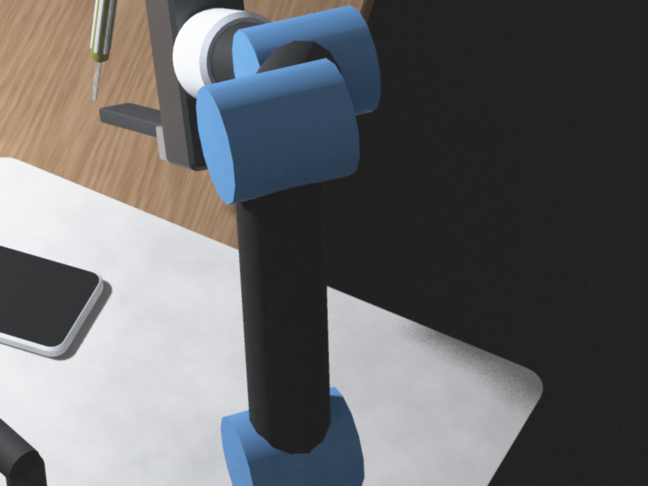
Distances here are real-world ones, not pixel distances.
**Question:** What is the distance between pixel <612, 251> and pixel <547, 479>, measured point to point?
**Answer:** roughly 0.34 metres

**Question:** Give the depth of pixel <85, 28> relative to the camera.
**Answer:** roughly 1.43 metres

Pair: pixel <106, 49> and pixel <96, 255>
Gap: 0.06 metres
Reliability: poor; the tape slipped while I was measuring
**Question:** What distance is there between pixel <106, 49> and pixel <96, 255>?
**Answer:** roughly 0.13 metres

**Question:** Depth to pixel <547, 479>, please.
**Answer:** roughly 1.98 metres

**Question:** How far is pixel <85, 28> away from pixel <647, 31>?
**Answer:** roughly 1.21 metres

